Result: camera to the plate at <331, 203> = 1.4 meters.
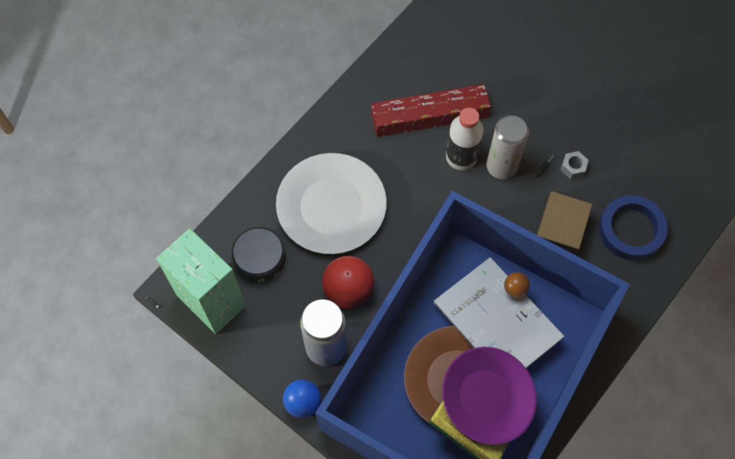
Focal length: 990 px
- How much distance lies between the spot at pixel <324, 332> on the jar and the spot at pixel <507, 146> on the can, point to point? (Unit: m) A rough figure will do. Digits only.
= 0.4
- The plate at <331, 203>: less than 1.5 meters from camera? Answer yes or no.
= Yes.
